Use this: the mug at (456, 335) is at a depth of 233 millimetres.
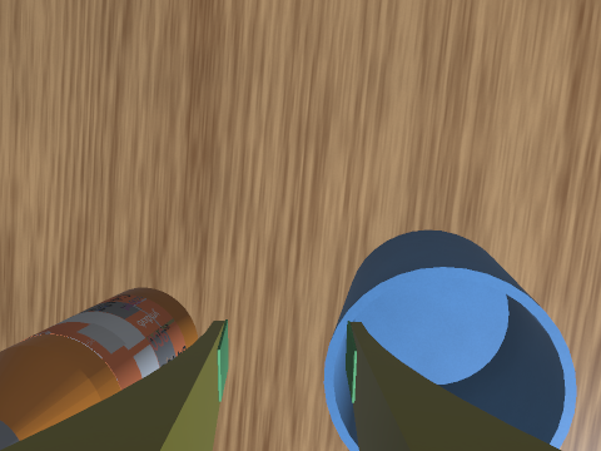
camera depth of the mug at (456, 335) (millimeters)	233
